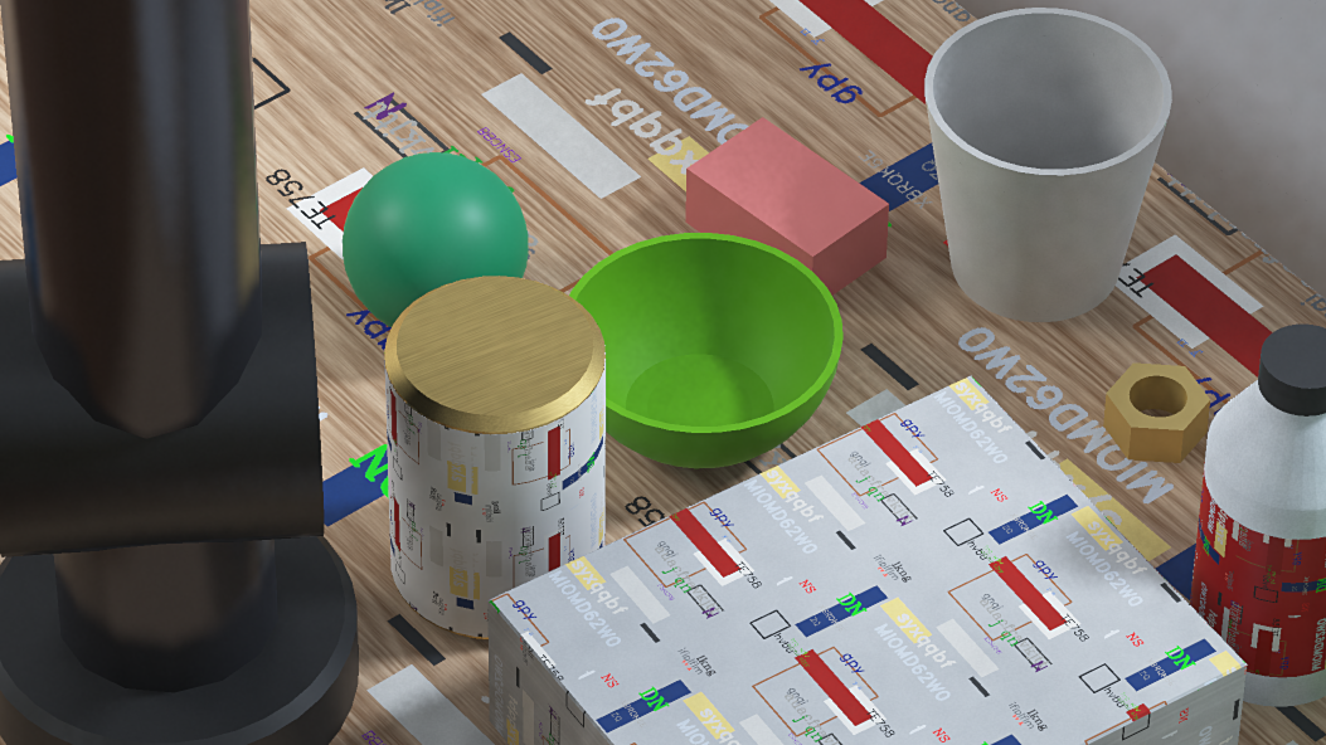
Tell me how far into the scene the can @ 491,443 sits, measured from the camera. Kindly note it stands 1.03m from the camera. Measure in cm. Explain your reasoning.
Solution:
Depth = 103.0 cm (given)
There's nothing to calculate: the depth is 103.0 cm.
